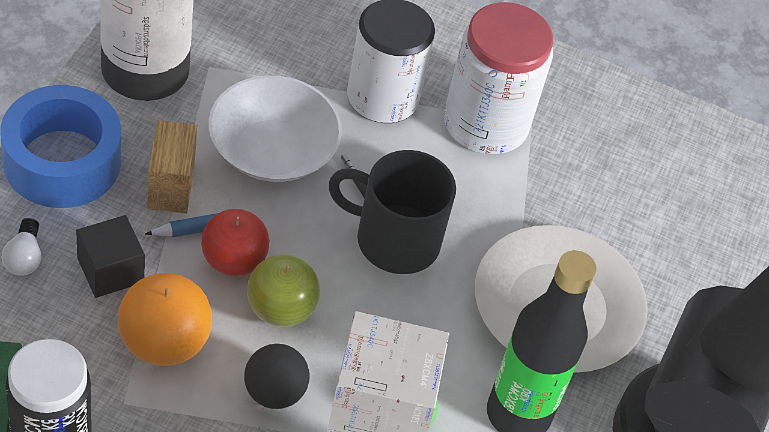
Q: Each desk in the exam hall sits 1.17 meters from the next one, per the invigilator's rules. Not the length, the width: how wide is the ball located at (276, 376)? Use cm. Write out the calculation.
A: Distance from the camera: about 141.5 cm
Edges: (253, 353), (299, 398)
Span in pixels = sqrt((299 - 253)^2 + (398 - 353)^2) = 64 px
Focal length: about 1650 px
Physical span = distance from the camera * span in pixels / focal length = 141.5 * 64 / 1650 = 5.5 cm
